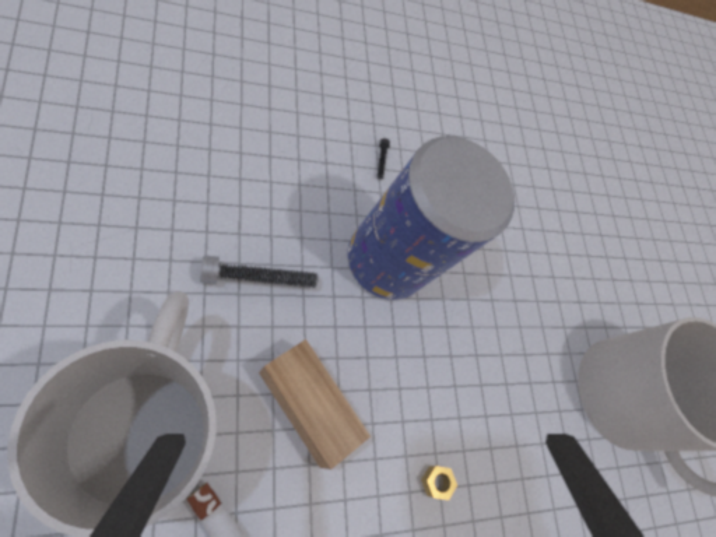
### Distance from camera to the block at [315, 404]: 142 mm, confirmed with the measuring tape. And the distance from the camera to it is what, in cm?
The stated value is 14.2cm.

